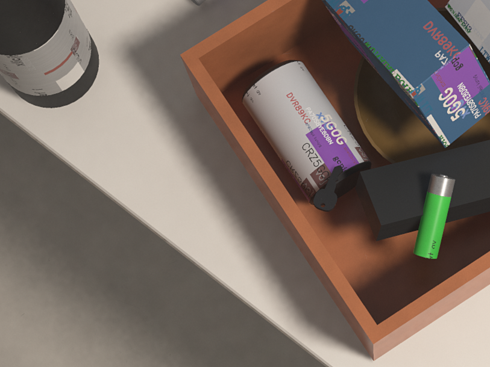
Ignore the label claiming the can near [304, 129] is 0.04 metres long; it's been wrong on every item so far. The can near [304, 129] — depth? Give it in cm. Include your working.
True span ≈ 13.1 cm
Endpoints: (265, 71), (347, 192)
Apparent span = sqrt((347 - 265)^2 + (192 - 71)^2) = 146 px
Focal length ≈ 1480 px
Distance = focal length * true span / apparent span = 1480 * 13.1 / 146 = 132.8 cm
